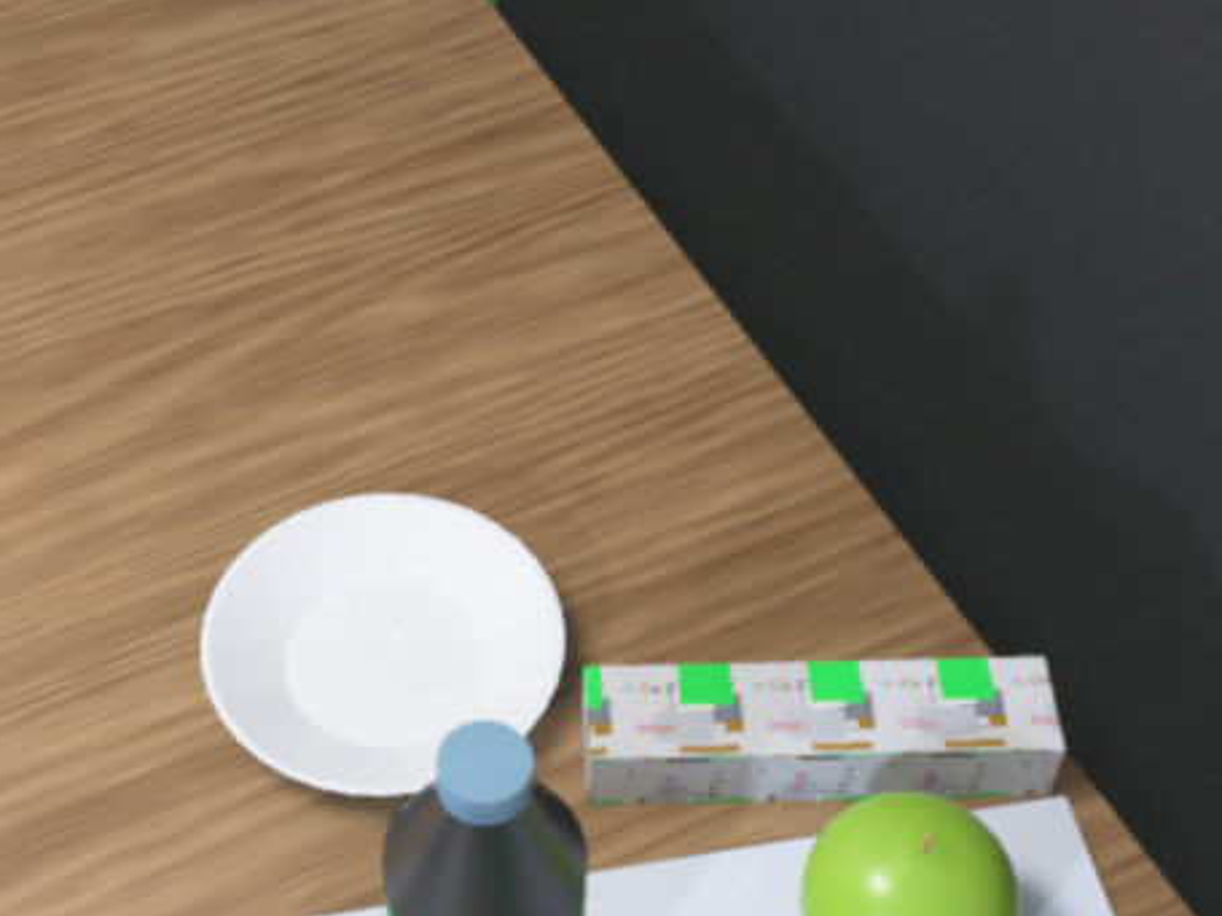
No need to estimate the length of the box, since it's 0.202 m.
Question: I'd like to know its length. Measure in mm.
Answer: 202

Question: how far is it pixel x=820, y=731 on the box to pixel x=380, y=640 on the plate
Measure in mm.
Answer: 207

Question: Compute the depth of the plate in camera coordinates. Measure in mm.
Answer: 997

